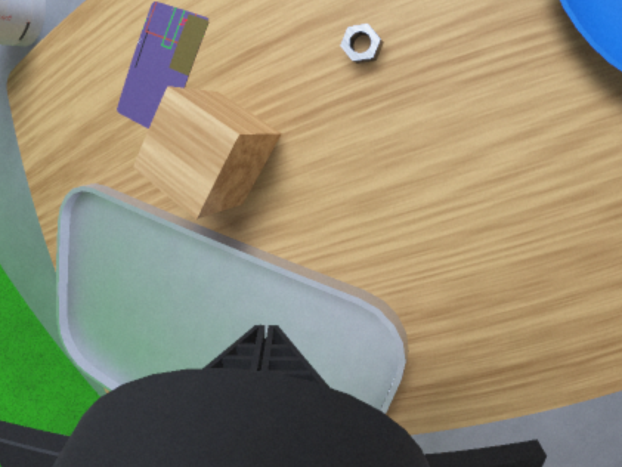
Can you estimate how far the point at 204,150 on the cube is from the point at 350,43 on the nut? 9.7 cm
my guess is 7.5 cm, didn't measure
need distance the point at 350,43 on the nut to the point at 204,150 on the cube 9.7 cm
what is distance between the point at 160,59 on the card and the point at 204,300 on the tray 17 cm
